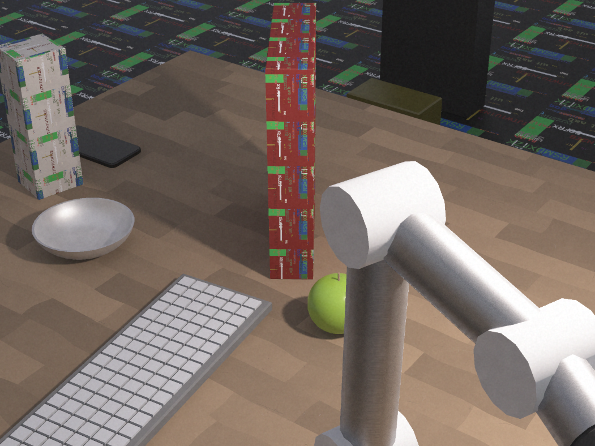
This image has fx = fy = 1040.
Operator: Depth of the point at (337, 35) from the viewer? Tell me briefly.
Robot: Somewhere near 409.4 cm.
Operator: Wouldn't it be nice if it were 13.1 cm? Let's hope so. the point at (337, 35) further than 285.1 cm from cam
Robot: yep
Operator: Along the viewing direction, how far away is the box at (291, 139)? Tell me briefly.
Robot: Around 120.9 cm.
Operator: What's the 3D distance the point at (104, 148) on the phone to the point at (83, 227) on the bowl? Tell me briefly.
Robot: roughly 22.4 cm
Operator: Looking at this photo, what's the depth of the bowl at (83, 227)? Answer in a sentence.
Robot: It's 141.4 cm away.
